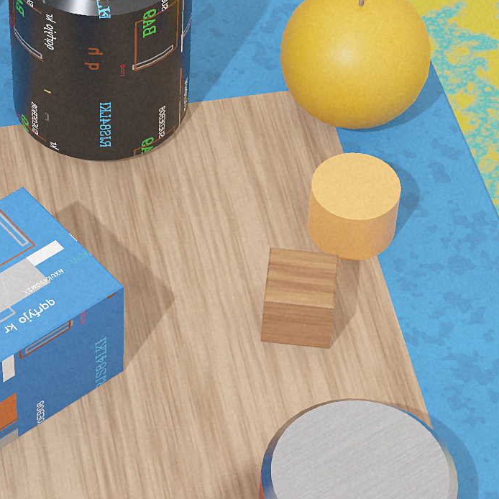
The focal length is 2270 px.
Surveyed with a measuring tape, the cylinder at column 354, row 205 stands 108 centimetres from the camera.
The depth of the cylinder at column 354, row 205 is 108 centimetres.
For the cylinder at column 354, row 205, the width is 4 centimetres.
